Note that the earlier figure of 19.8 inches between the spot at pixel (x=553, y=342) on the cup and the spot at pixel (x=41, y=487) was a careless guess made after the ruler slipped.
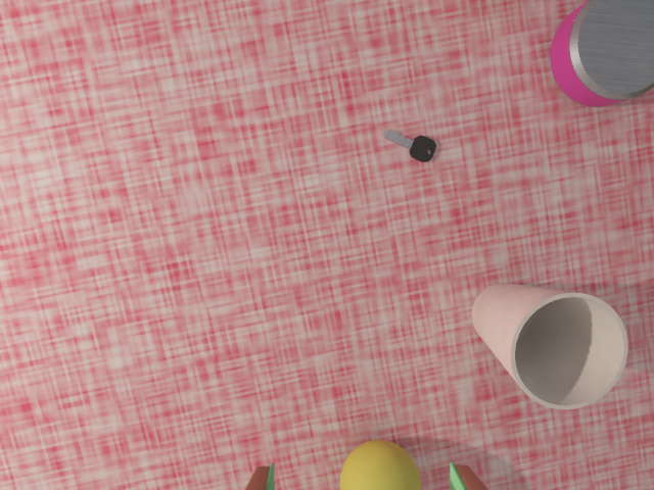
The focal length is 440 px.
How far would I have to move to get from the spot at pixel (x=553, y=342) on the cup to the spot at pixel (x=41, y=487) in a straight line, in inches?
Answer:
17.9
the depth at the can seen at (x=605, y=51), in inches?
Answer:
13.2
